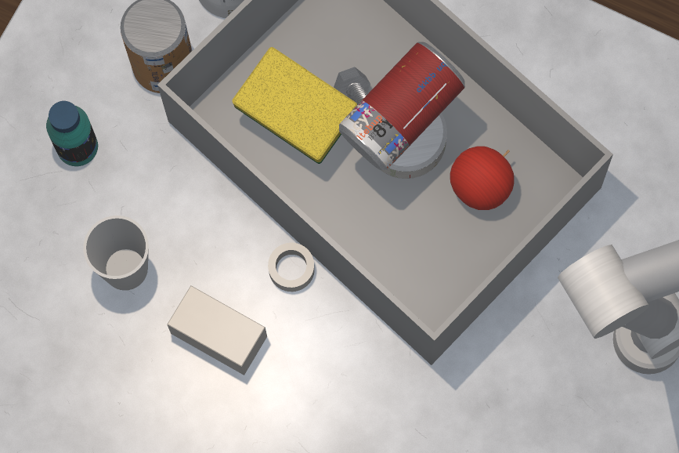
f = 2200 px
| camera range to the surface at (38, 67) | 8 ft |
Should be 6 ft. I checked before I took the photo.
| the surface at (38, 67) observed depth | 6 ft |
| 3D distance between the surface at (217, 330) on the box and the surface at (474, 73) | 1 ft |
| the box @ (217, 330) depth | 6 ft |
